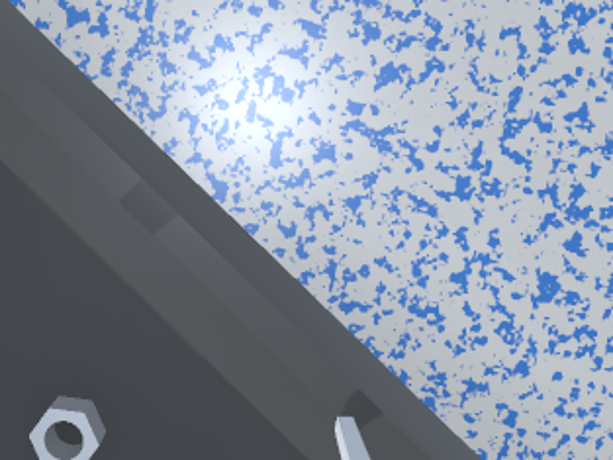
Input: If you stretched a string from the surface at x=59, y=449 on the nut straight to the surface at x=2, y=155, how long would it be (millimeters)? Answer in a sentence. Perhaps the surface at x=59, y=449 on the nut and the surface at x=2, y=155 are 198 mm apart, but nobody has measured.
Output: The direct distance between the surface at x=59, y=449 on the nut and the surface at x=2, y=155 works out to 95 mm.
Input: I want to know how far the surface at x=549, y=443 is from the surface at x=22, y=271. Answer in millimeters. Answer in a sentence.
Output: The distance from the surface at x=549, y=443 to the surface at x=22, y=271 is 175 mm.
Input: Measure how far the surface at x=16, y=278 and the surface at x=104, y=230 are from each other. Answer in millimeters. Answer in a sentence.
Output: Measured point to point, the surface at x=16, y=278 and the surface at x=104, y=230 are 33 mm apart.
